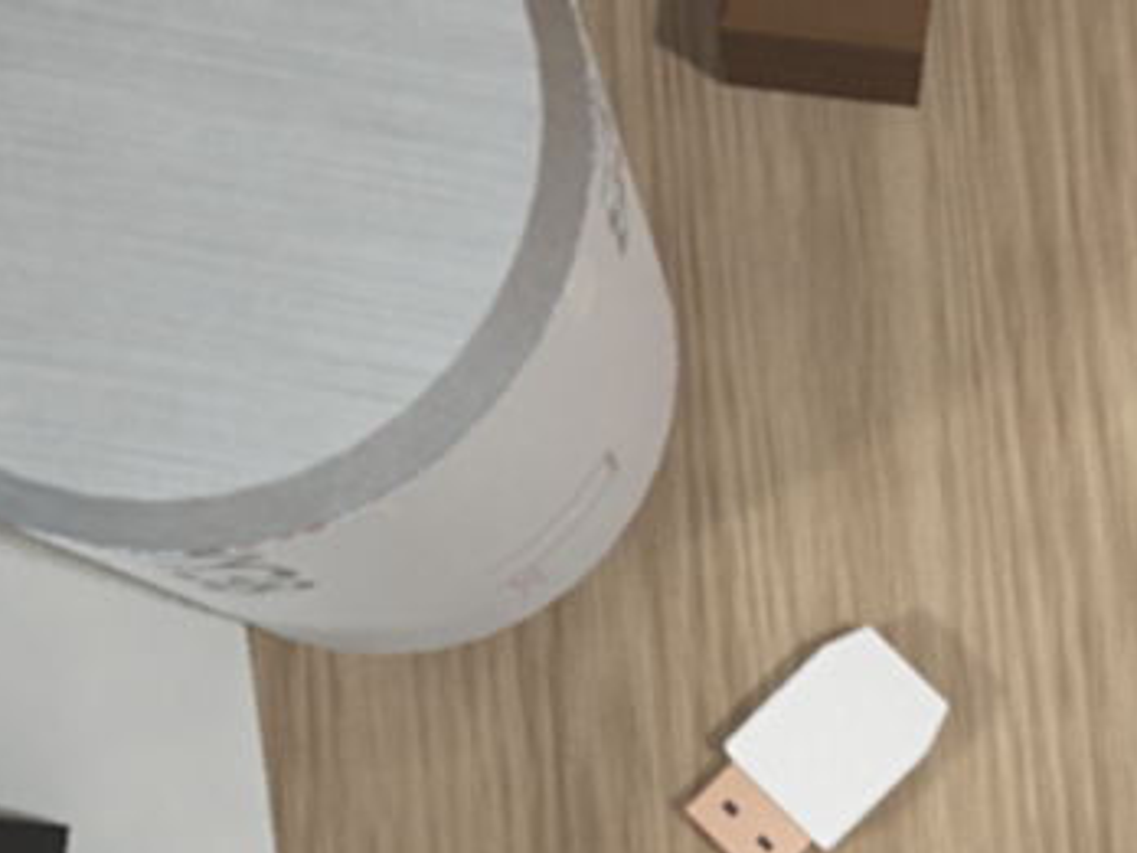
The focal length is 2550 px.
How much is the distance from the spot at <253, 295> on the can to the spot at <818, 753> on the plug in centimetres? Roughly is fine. 12 centimeters.
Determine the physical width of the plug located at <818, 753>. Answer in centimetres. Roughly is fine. 2 centimeters.
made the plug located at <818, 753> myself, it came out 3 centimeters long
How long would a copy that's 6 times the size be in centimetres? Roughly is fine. 18 centimeters.
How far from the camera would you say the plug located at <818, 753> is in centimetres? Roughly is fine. 29 centimeters.
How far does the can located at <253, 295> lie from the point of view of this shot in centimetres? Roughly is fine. 20 centimeters.
